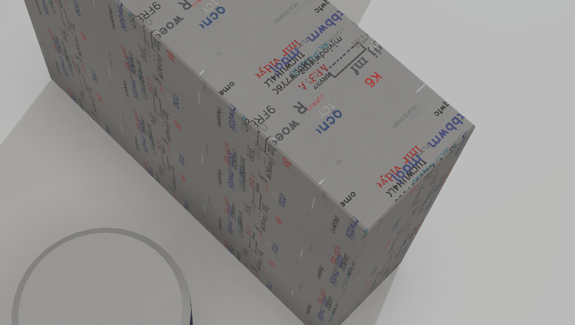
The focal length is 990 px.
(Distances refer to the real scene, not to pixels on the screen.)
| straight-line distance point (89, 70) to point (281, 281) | 14cm. |
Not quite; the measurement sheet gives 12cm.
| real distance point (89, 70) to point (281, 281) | 12cm. |
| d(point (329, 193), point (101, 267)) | 15cm. |
